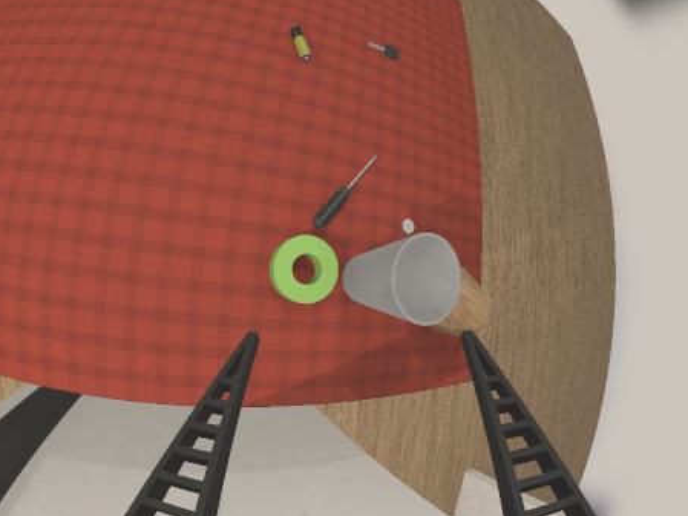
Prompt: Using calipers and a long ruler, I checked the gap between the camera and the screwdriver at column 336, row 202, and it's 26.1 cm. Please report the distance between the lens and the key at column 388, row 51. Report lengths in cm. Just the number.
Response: 31.1

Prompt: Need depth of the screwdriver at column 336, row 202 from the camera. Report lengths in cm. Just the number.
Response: 26.1

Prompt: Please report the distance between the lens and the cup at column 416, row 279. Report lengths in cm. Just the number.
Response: 25.5

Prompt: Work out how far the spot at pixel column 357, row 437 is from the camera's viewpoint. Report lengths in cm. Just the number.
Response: 102.6

